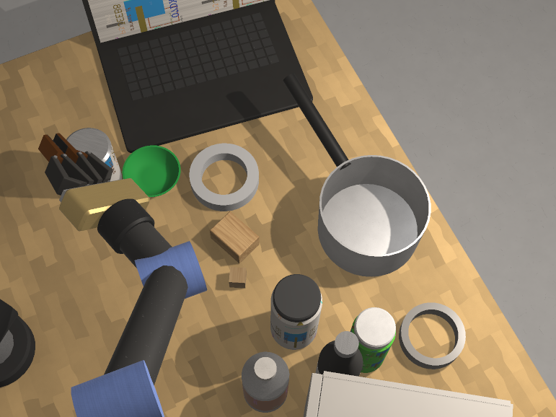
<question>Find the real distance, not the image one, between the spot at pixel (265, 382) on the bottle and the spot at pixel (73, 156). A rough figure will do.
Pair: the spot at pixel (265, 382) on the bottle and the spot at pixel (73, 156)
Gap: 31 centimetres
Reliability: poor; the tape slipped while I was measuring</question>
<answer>About 39 centimetres, straight-line.</answer>
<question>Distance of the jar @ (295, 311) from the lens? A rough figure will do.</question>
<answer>Depth: 114 centimetres.</answer>
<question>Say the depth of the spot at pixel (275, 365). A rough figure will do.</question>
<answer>It's about 112 centimetres away.</answer>
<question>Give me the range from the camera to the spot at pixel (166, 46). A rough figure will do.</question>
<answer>Estimated at 149 centimetres.</answer>
